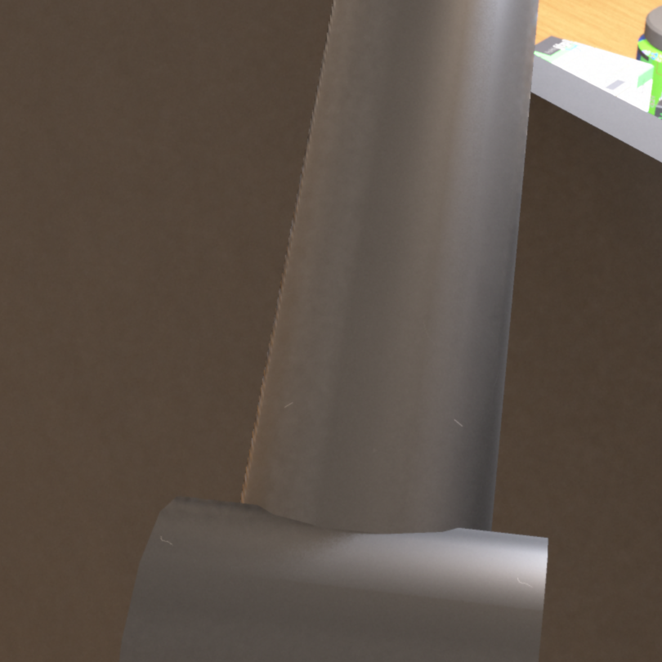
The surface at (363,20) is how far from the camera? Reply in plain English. Roughly 0.443 m.
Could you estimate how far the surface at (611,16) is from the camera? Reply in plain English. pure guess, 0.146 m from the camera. Its depth is about 3.917 m.
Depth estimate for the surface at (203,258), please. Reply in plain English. Roughly 0.73 m.
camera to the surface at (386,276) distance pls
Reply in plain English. Its depth is about 0.39 m.
